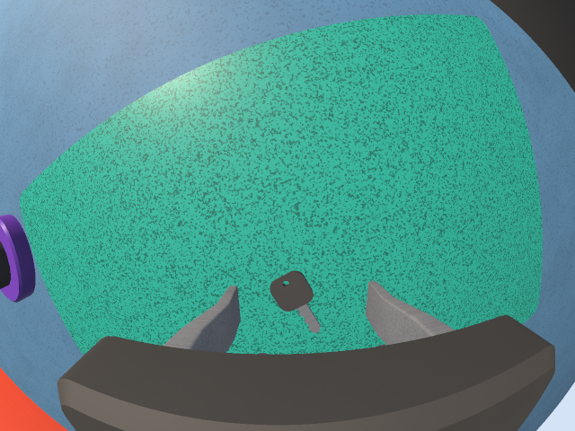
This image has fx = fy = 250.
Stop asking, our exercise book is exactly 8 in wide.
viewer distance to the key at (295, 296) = 5.7 in
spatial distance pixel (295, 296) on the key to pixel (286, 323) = 0.9 in
